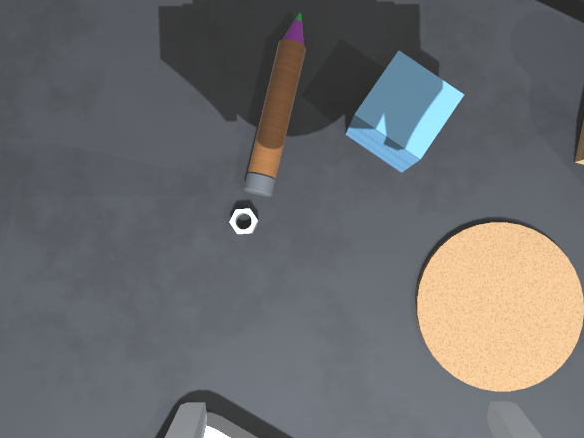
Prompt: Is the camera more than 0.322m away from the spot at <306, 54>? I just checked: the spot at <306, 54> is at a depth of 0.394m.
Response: yes

